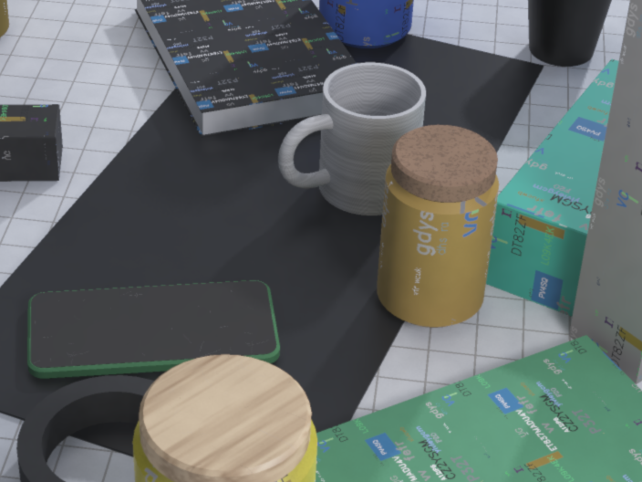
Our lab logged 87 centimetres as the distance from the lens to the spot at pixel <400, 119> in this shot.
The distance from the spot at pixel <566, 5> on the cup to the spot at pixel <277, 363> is 35 centimetres.
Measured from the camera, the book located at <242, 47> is 101 centimetres away.
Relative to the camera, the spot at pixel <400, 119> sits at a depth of 87 centimetres.
